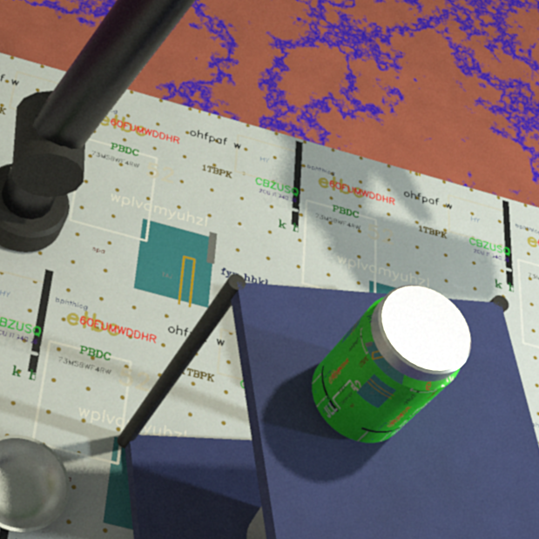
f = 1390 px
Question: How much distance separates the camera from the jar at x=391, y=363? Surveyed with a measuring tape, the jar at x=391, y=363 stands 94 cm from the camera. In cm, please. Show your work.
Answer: Distance from the camera = 94.0 cm (given)
So the depth is 94.0 cm.
